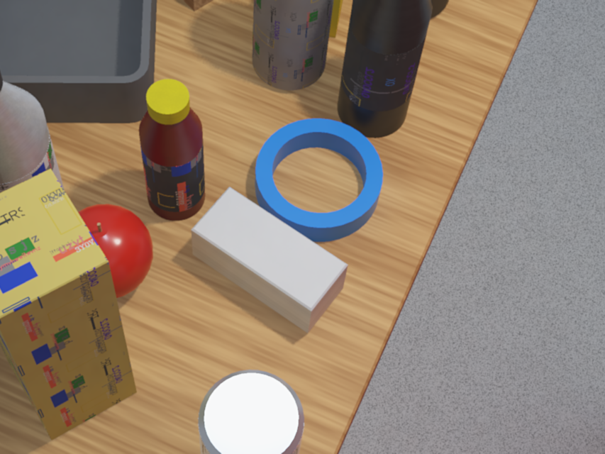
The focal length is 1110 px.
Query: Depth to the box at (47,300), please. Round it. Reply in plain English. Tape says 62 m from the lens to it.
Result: Roughly 62 cm. The 62 m figure must have the wrong number or unit.
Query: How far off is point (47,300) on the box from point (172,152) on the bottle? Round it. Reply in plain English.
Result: 21 cm
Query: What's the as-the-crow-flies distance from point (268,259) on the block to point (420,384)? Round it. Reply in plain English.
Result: Roughly 93 cm in a straight line.
